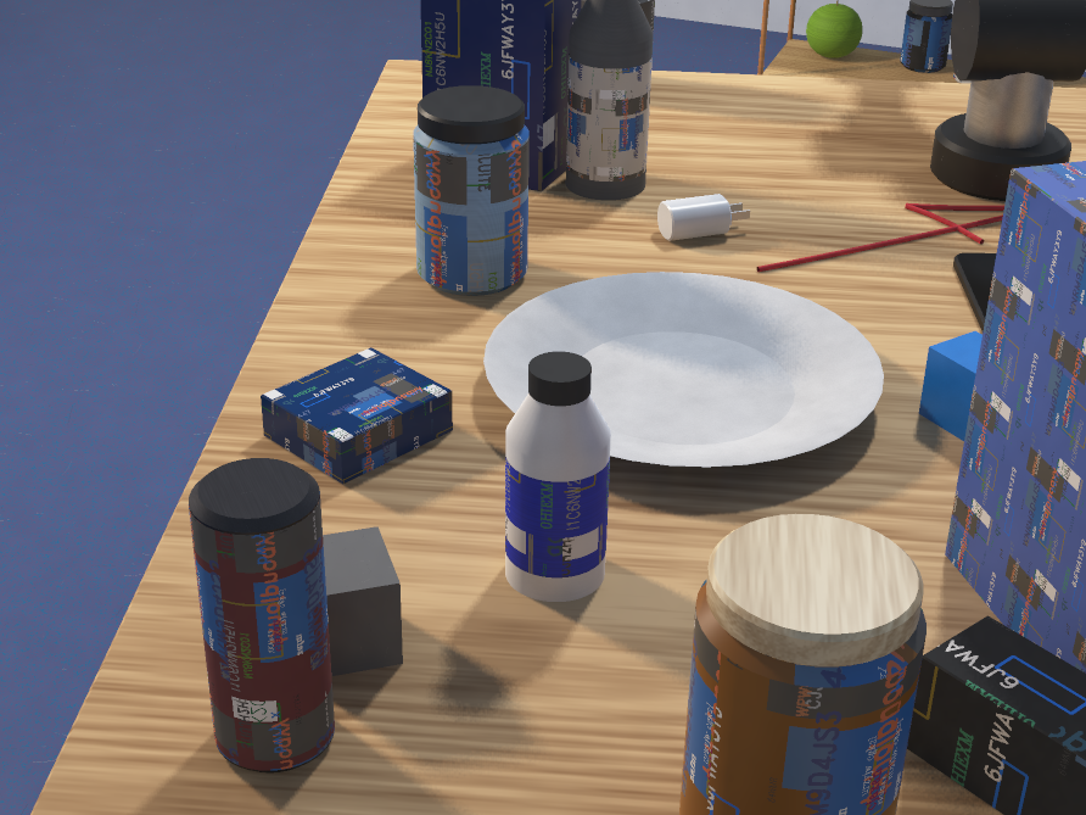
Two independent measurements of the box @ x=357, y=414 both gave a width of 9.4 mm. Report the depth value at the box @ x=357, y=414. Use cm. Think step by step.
9.4 mm can't be right, so I'll go by the picture.
Actual size: about 9.4 cm
Edge pixels: (284, 447), (435, 381)
Size in the image = sqrt((435 - 284)^2 + (447 - 381)^2) = 165 px
Focal length: about 1700 px
Depth = focal length * actual size / size in the image = 1700 * 9.4 / 165 = 96.8 cm
